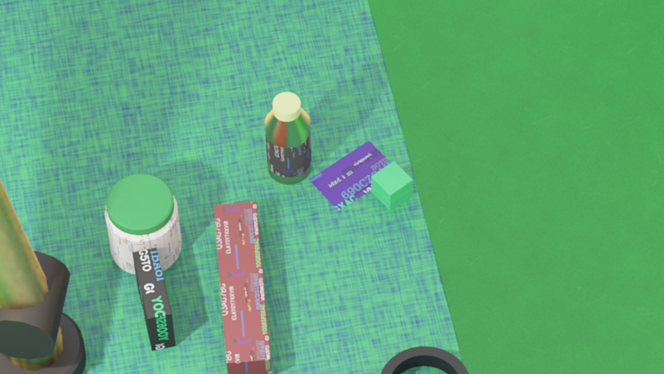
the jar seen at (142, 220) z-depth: 2.6 m
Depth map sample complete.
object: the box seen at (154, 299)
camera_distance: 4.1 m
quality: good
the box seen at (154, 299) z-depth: 4.1 m
